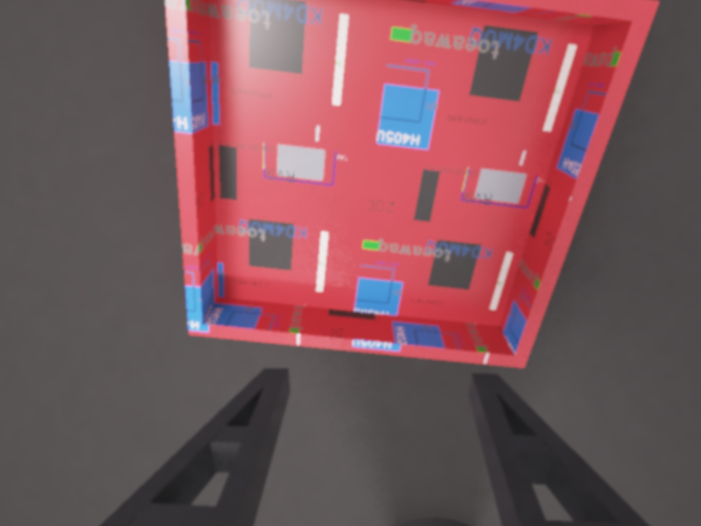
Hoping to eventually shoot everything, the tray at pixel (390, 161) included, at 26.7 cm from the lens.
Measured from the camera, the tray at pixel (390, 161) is 20.8 cm away.
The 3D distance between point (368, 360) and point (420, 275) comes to 6.8 cm.
